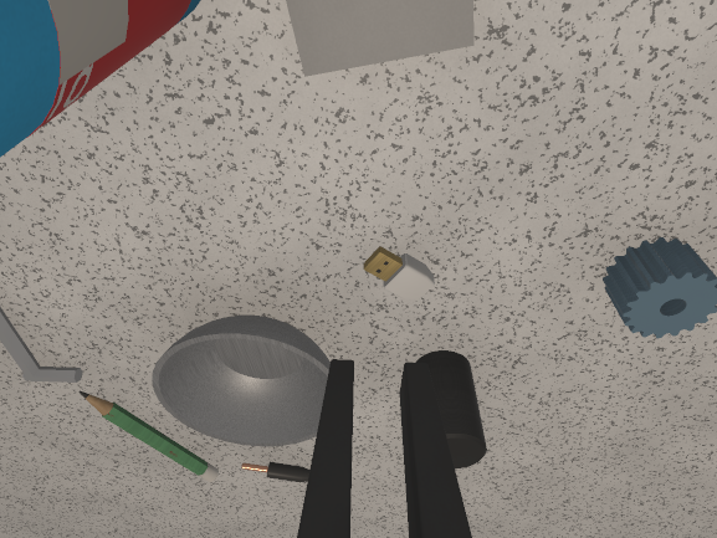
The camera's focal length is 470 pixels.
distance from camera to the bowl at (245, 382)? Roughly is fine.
approximately 0.26 metres

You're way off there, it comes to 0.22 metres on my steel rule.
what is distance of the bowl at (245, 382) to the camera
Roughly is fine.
0.22 metres

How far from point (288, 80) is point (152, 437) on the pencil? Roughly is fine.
approximately 0.21 metres

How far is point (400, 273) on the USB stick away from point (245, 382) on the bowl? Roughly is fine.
approximately 0.1 metres

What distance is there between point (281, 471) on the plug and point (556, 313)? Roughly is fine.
approximately 0.18 metres

